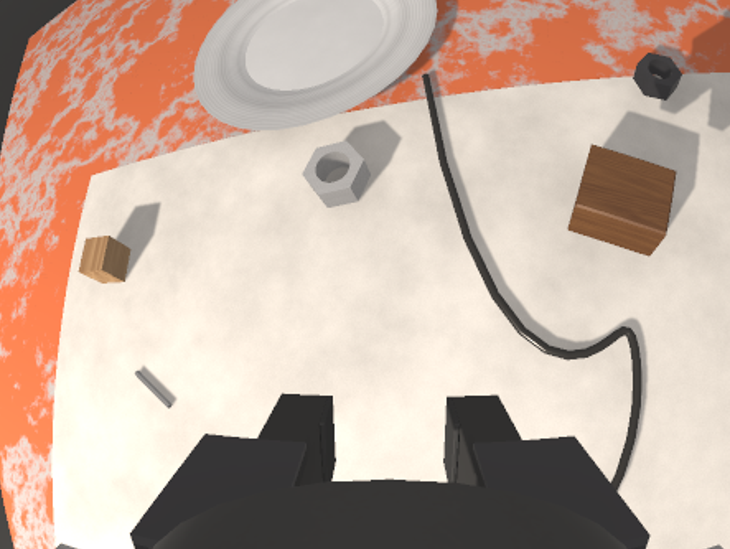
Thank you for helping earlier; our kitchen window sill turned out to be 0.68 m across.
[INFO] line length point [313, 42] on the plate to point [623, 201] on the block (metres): 0.3
